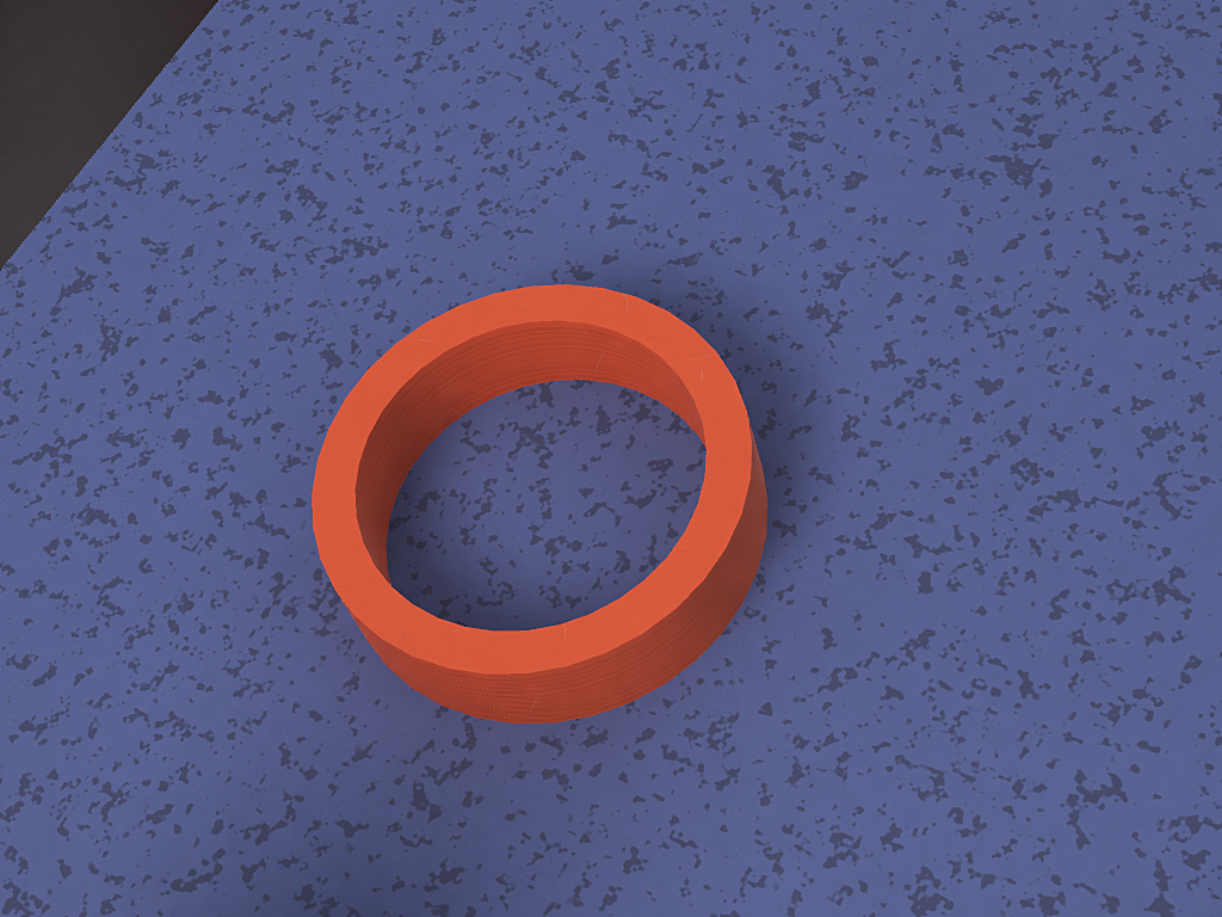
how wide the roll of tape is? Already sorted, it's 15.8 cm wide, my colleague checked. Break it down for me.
Real size ≈ 15.8 cm (as stated)
There's nothing to calculate: the width is 15.8 cm.
